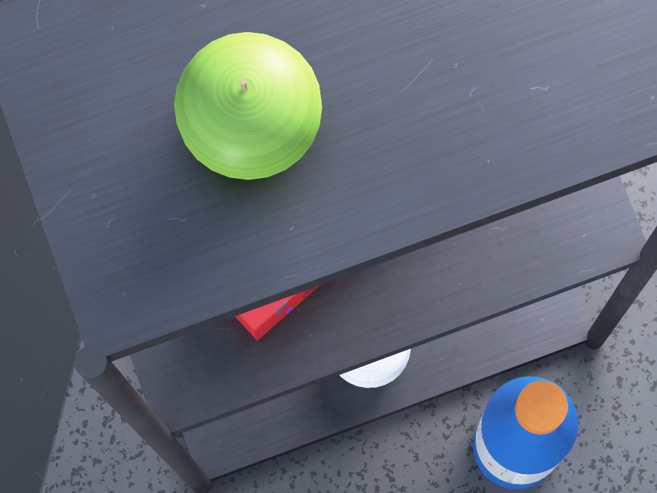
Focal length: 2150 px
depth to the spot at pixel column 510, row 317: 149 cm
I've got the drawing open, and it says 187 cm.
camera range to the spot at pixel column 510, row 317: 187 cm
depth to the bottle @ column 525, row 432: 162 cm
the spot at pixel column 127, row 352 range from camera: 113 cm
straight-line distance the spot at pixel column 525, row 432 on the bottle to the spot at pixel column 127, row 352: 55 cm
